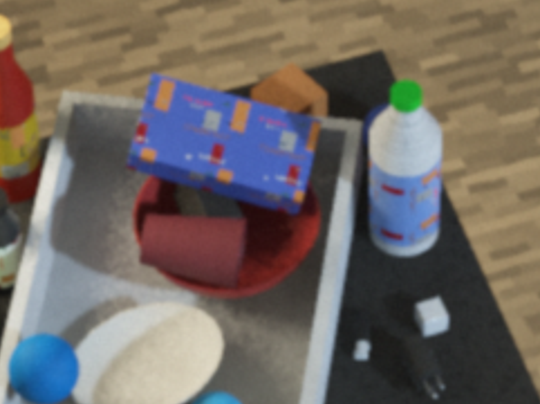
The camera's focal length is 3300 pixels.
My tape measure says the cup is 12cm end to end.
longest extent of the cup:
12cm
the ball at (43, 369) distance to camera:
368cm
